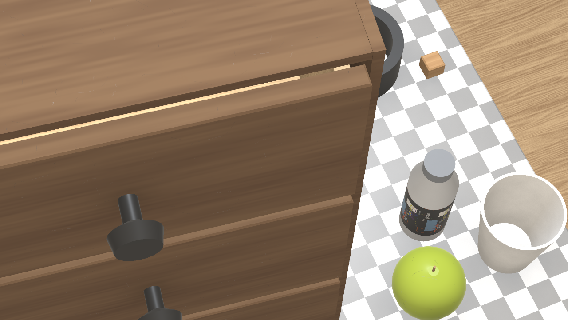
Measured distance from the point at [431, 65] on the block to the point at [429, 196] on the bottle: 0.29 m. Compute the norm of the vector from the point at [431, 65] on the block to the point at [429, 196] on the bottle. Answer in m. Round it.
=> 0.29 m
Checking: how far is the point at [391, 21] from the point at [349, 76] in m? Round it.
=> approximately 0.98 m
